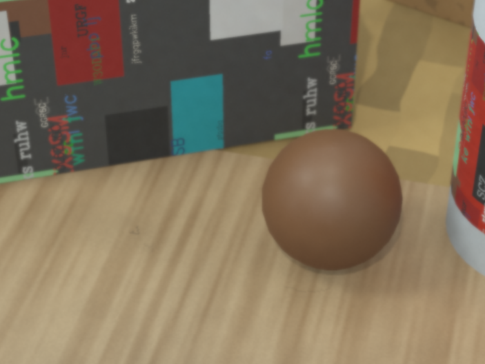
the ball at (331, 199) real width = 3.9 cm.
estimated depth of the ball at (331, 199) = 34.8 cm.
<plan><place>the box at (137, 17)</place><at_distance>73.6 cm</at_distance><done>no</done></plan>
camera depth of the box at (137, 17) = 37.5 cm.
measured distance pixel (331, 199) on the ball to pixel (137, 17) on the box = 8 cm.
